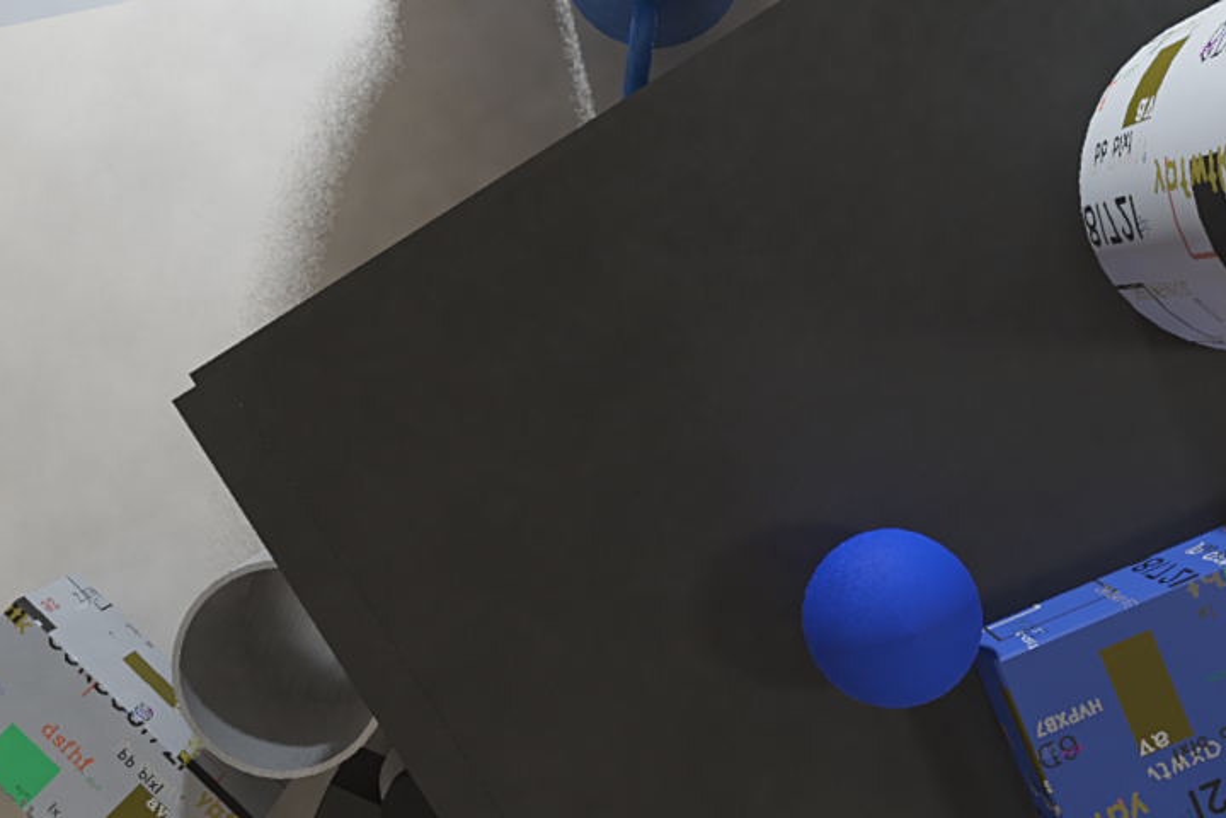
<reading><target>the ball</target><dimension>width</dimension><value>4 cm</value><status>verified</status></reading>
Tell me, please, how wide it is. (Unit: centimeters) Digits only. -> 4
